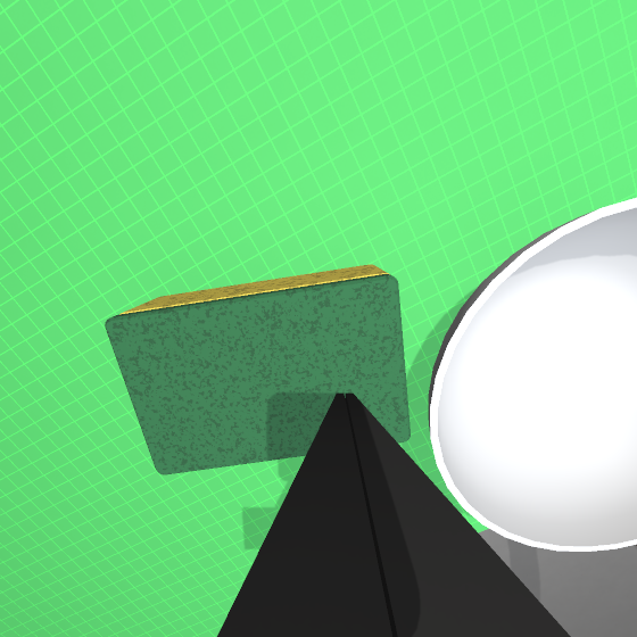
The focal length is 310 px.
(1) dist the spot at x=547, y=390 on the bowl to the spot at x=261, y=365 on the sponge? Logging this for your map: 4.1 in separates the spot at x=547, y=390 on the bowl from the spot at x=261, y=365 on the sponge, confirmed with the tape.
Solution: 4.1 in
